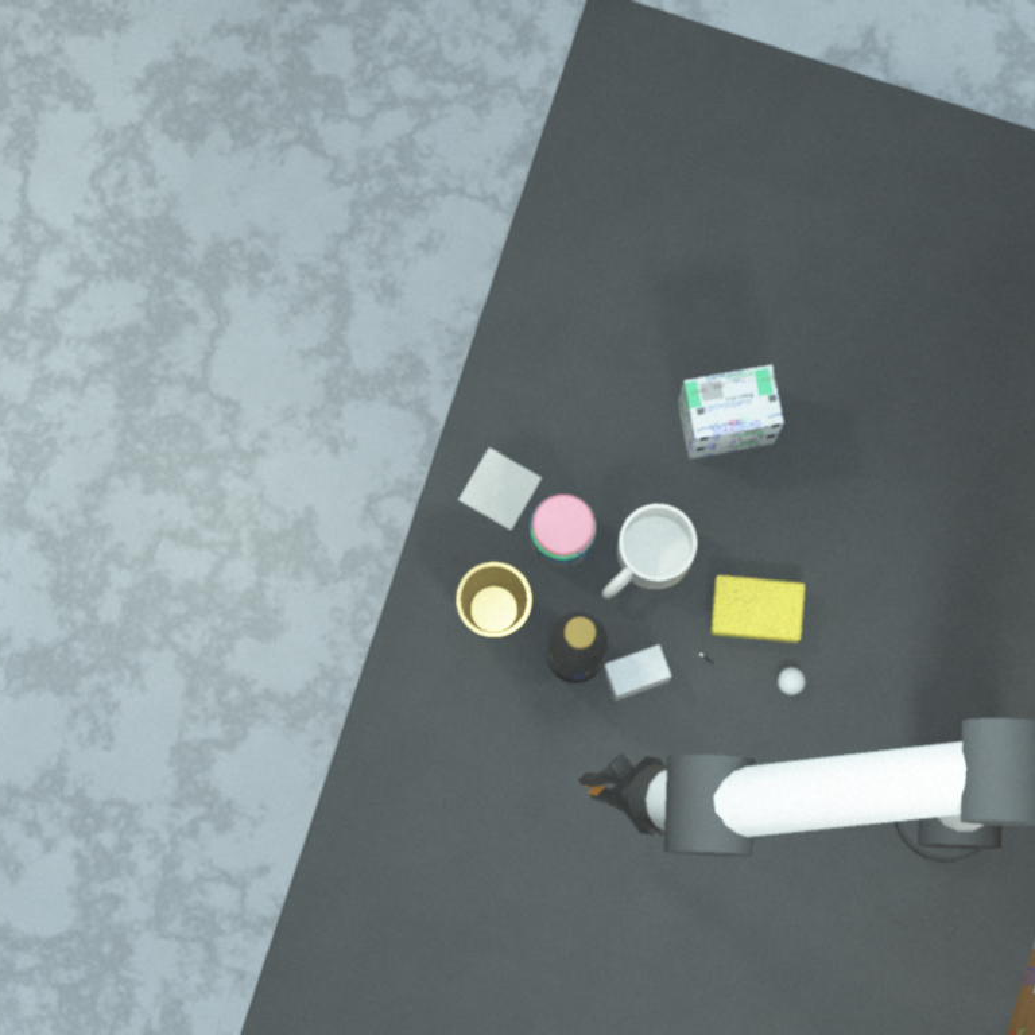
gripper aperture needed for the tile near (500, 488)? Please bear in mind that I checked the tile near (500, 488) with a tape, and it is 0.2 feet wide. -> 0.2 feet
